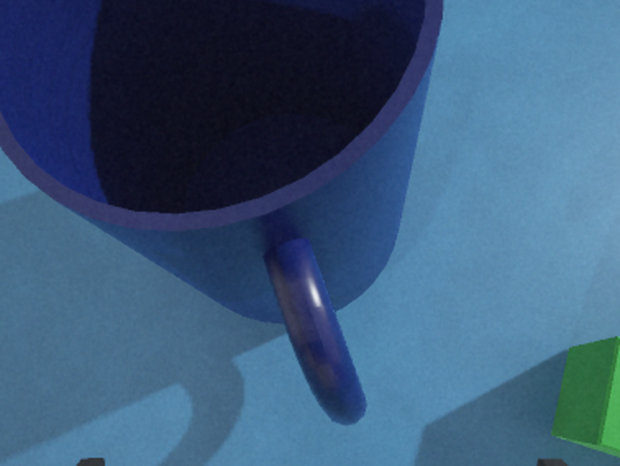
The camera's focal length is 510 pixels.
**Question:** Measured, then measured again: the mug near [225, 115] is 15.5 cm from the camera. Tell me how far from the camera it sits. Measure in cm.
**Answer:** 15.5 cm.

